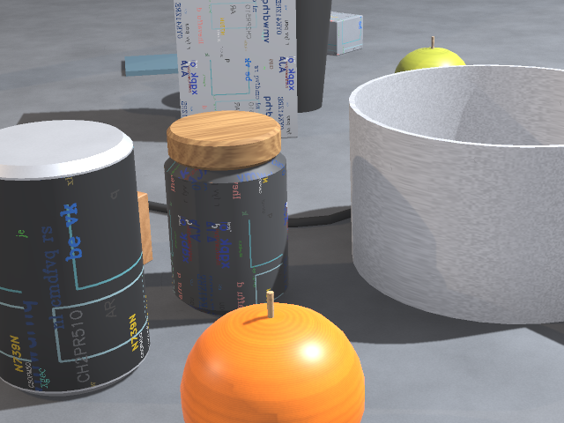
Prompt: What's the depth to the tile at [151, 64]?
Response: 39.8 in

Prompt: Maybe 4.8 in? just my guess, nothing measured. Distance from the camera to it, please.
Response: 39.8 in

